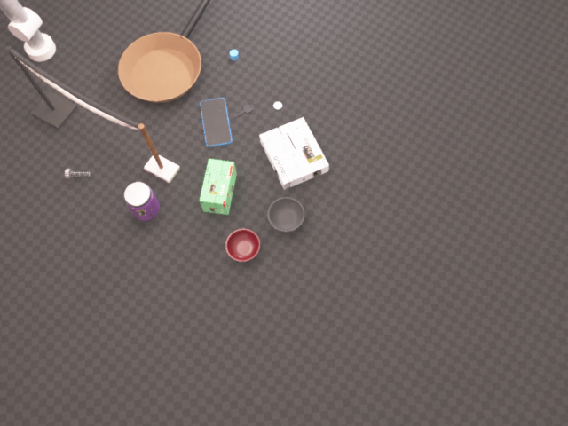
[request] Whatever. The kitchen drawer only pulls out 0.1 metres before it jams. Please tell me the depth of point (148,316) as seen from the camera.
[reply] 1.39 metres
